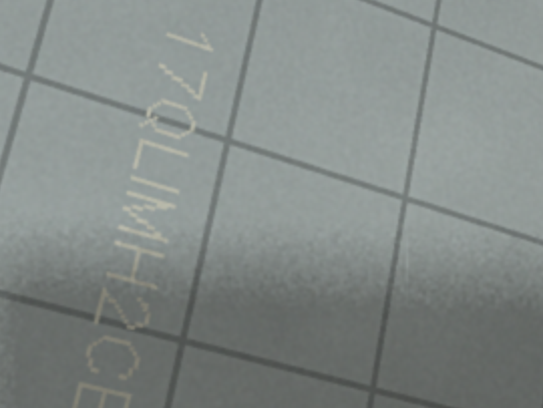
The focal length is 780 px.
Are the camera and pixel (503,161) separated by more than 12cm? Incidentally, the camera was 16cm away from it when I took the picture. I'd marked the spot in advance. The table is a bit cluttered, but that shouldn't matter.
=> Yes
